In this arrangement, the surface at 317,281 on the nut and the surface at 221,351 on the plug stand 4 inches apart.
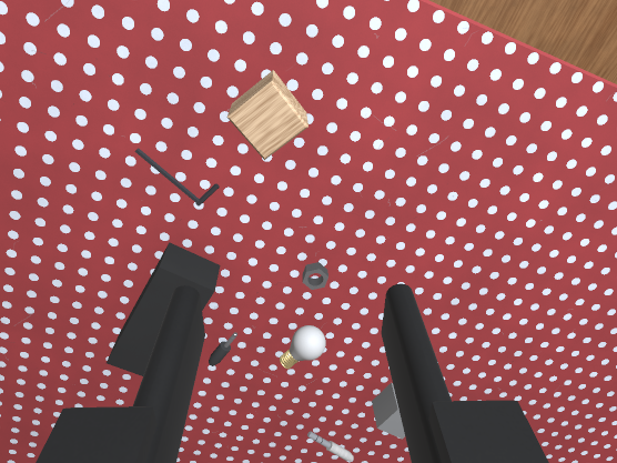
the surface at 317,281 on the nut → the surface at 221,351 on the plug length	4 inches.
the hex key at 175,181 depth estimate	12 inches.
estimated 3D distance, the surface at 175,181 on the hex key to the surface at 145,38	4 inches.
